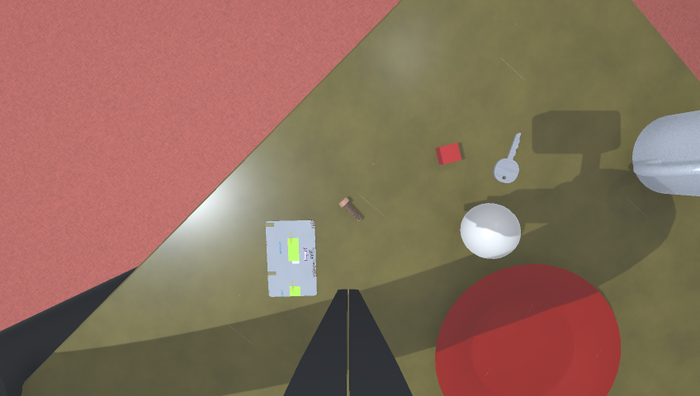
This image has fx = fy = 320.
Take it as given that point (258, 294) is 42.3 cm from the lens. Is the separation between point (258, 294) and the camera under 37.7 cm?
Nope
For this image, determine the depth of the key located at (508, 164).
40.9 cm
